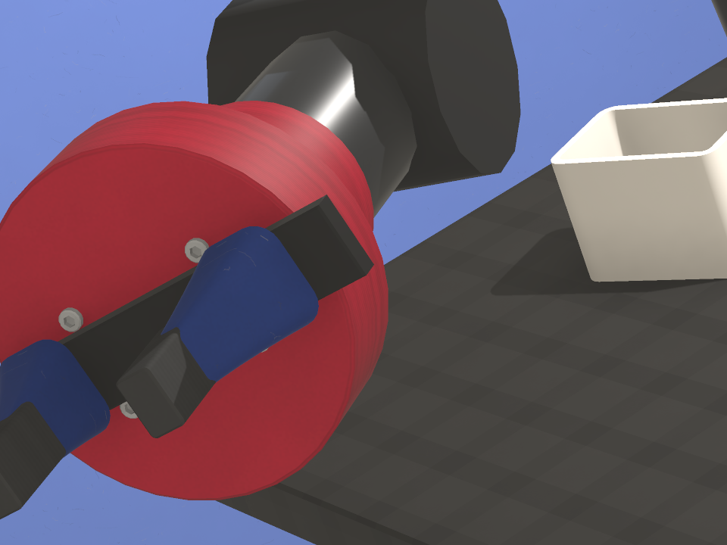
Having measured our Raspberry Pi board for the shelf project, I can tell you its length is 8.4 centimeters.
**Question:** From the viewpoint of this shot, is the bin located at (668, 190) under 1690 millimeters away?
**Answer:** yep

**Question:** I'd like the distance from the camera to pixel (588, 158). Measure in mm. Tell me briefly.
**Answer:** In camera coordinates, pixel (588, 158) has a depth of 1425 millimeters.

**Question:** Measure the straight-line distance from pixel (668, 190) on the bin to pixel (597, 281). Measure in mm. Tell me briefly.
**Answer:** The vector from pixel (668, 190) on the bin to pixel (597, 281) has a length of 73 millimeters.

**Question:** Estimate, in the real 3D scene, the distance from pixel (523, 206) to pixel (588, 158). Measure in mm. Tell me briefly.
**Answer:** The direct distance between pixel (523, 206) and pixel (588, 158) works out to 150 millimeters.

